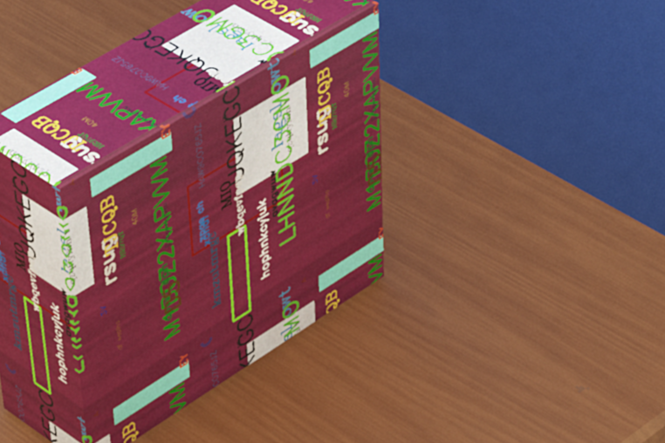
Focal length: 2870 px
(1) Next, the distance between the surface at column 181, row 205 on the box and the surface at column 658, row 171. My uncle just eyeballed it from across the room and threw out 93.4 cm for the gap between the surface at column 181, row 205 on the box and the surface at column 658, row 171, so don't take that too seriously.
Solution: ~19.8 cm
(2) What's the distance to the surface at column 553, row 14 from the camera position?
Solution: ~75.4 cm
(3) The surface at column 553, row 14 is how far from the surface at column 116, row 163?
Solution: ~21.2 cm
